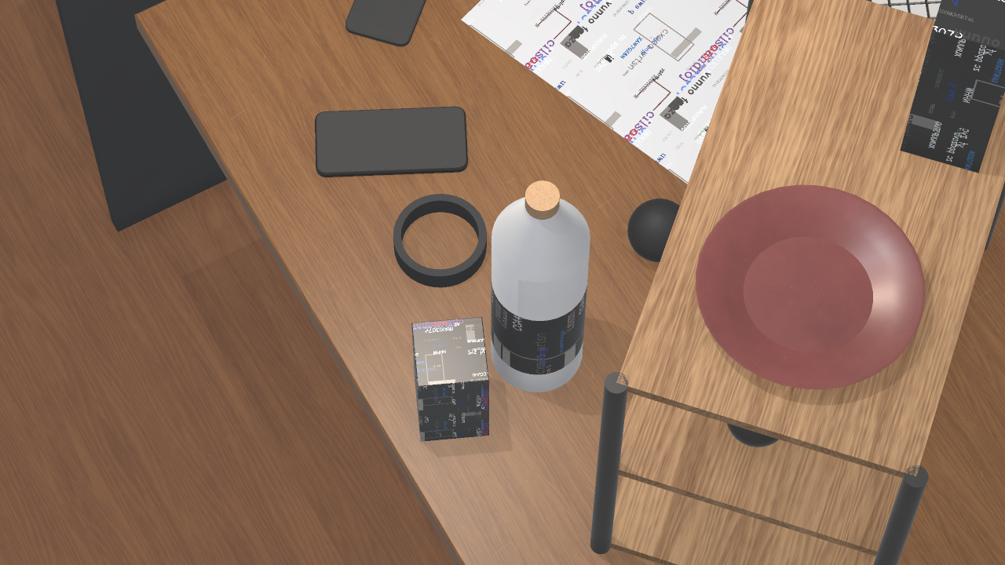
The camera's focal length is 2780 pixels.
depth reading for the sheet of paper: 9.3 feet
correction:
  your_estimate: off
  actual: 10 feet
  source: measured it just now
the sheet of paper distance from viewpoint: 10 feet
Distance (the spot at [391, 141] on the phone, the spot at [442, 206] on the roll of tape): 0.3 feet
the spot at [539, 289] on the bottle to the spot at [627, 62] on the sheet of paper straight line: 1.6 feet
